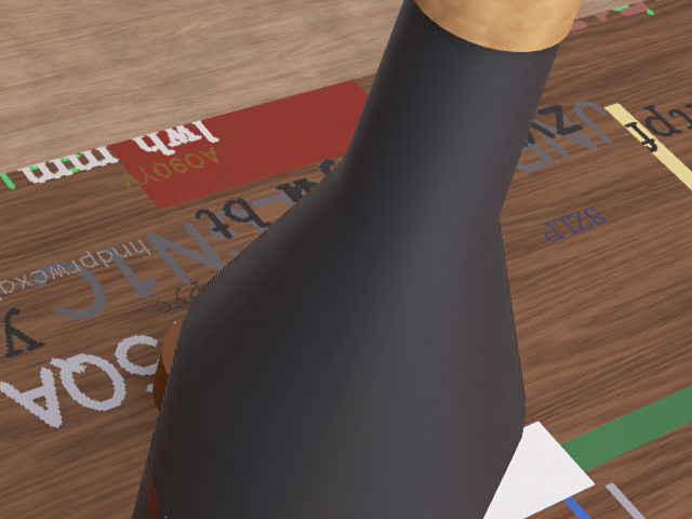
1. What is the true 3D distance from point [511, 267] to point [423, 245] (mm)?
approximately 374 millimeters
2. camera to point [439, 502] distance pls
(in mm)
approximately 349 millimeters
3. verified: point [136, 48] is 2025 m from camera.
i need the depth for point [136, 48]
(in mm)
Roughly 2025 millimeters. The 2025 m figure must have the wrong number or unit.
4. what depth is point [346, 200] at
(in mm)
approximately 330 millimeters
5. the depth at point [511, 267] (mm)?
approximately 695 millimeters
